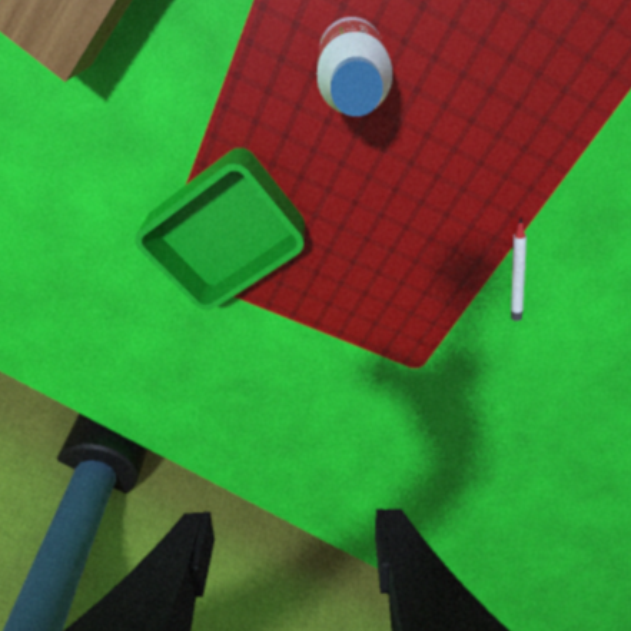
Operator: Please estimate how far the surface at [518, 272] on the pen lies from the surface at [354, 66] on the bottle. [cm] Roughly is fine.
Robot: 26 centimeters.
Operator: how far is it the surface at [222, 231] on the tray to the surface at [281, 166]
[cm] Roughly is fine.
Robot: 8 centimeters.
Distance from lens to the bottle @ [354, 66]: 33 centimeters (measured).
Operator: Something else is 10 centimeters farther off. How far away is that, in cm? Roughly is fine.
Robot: 43 centimeters.
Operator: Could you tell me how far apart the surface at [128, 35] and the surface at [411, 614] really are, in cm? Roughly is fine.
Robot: 43 centimeters.
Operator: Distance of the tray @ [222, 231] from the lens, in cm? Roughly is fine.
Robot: 50 centimeters.
